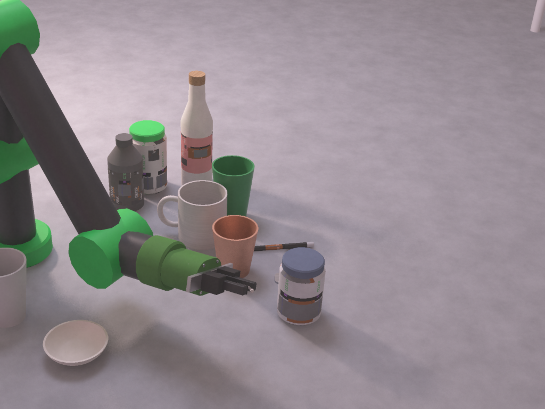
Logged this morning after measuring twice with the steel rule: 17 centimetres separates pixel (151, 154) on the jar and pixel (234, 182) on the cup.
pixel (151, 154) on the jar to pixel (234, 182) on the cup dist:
17 centimetres
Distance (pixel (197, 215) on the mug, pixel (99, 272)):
22 centimetres
